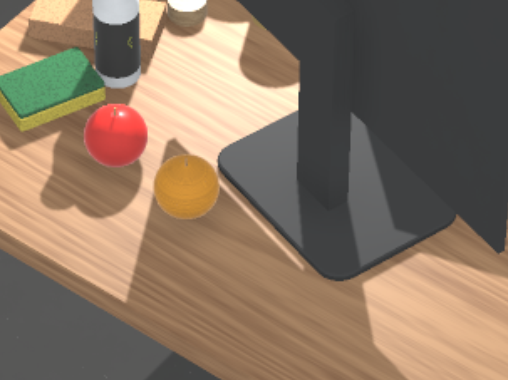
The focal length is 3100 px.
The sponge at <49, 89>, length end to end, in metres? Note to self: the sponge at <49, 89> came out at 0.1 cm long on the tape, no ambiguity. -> That 0.1 cm doesn't fit this picture. I'd estimate 0.1 m.
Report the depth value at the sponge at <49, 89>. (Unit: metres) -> 3.27 m or so.
